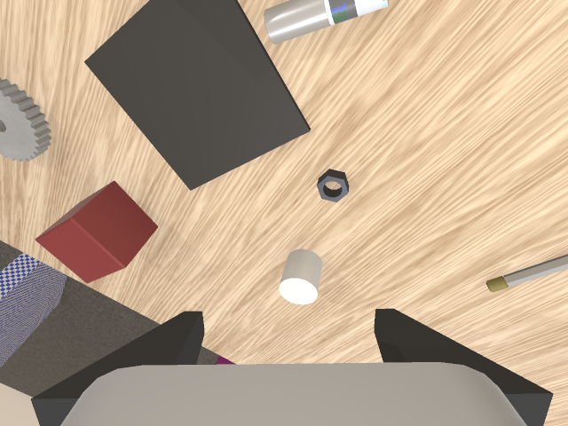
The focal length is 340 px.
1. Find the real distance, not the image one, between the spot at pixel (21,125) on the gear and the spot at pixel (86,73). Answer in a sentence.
As the crow flies, the spot at pixel (21,125) on the gear to the spot at pixel (86,73) is 0.06 m.
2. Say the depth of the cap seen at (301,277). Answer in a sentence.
Along the camera's viewing axis, the cap seen at (301,277) is 0.21 m out.
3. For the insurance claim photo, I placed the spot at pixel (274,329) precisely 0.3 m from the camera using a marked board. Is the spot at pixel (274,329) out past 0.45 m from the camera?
no
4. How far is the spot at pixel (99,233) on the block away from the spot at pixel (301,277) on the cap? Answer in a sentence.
The straight-line distance between the spot at pixel (99,233) on the block and the spot at pixel (301,277) on the cap is 0.13 m.
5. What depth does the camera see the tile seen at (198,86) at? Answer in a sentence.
The scene depth at the tile seen at (198,86) is 0.18 m.
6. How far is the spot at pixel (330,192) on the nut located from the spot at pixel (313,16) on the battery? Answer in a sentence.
Going straight from the spot at pixel (330,192) on the nut to the spot at pixel (313,16) on the battery covers 0.09 m.
